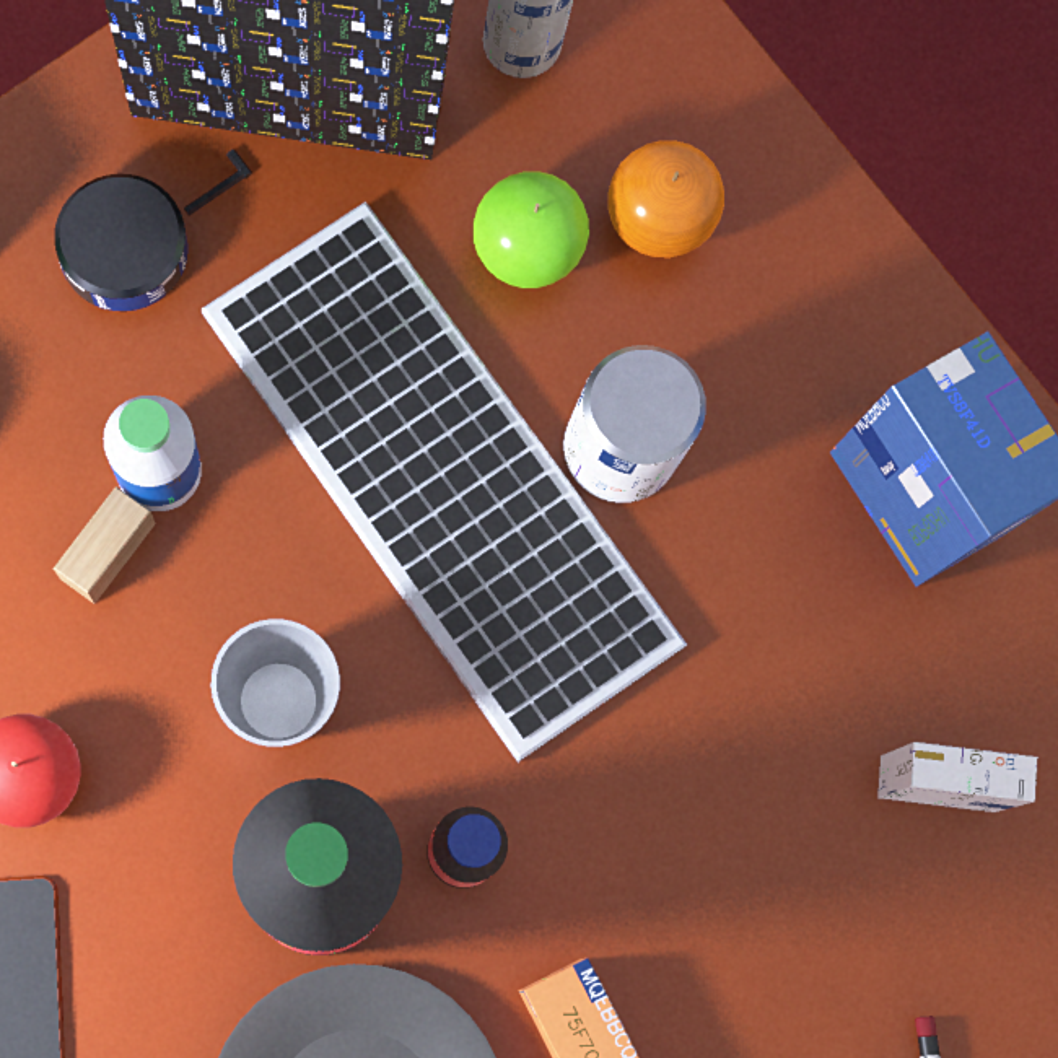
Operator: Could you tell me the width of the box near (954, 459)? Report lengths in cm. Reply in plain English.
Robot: The box near (954, 459) measures 10.4 cm across.
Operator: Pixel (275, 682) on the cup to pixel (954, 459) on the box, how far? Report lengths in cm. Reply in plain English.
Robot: A straight line from pixel (275, 682) on the cup to pixel (954, 459) on the box would be 43.4 cm long.
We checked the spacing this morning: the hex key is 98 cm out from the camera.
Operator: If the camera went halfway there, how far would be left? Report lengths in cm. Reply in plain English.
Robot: Going by the figure you gave, it's 49 cm.
